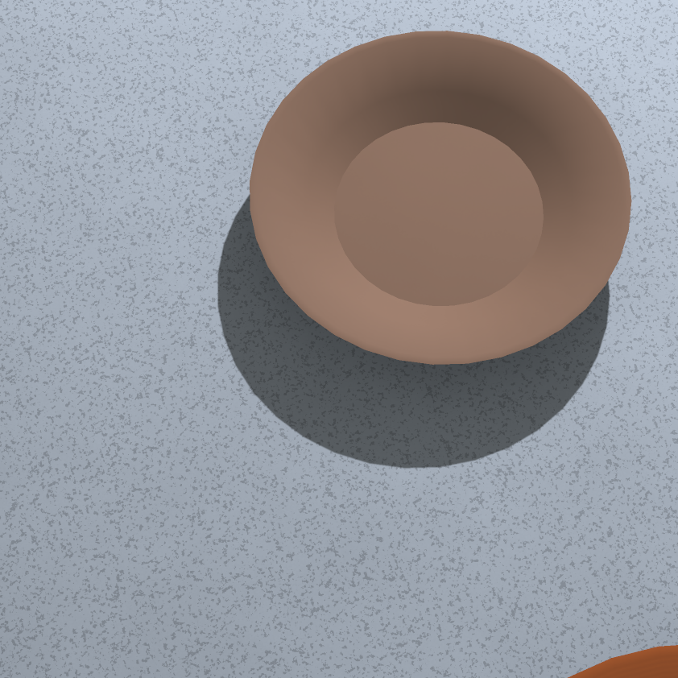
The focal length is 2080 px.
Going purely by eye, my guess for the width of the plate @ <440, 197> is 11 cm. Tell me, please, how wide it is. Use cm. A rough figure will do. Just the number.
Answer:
14
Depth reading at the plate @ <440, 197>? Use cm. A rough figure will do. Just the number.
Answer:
81
